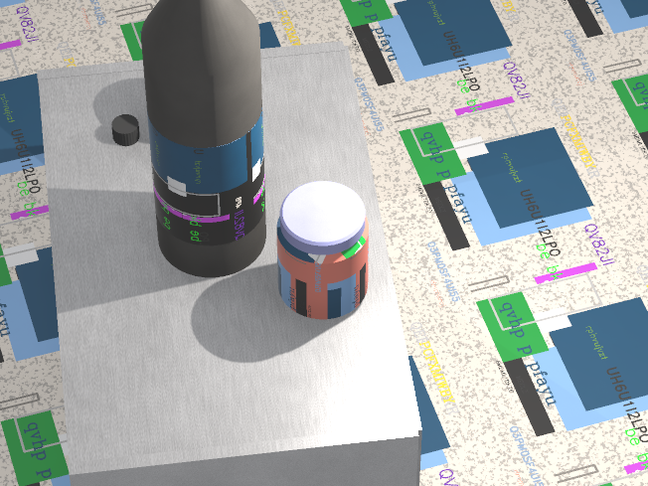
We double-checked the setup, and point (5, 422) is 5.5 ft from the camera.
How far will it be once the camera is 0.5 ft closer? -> 5 ft
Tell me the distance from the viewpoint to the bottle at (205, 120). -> 4.6 ft
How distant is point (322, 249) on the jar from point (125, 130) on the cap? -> 0.7 ft
